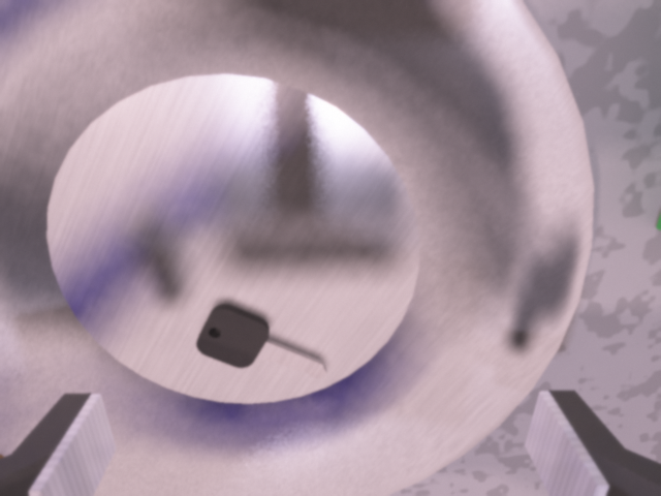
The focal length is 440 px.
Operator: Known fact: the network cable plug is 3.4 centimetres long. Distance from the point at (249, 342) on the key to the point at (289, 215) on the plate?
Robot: 4.4 centimetres
